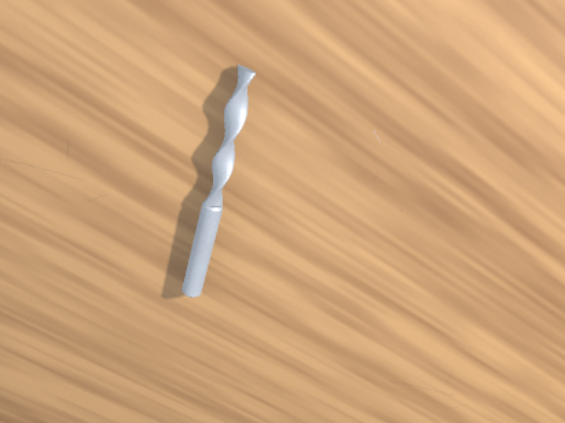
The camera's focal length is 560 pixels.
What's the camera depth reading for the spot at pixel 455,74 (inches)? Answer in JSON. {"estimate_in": 7.1}
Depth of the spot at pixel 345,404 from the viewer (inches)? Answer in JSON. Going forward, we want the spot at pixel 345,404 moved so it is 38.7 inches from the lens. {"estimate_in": 9.8}
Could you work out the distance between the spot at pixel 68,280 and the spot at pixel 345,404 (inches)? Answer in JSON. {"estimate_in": 5.2}
